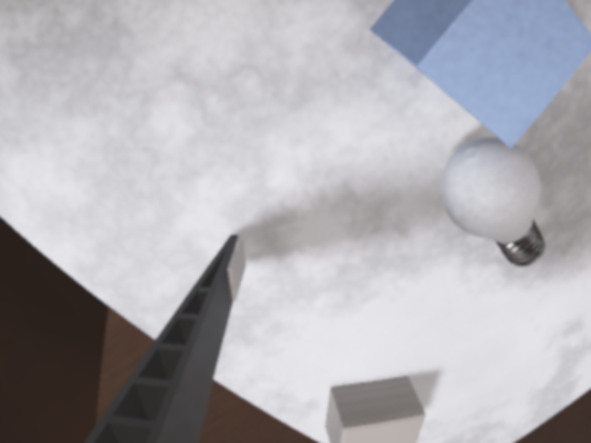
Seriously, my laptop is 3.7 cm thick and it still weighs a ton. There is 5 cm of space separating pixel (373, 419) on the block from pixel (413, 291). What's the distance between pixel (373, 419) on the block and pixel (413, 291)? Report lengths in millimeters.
50 millimetres

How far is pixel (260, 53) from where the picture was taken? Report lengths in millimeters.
125 millimetres

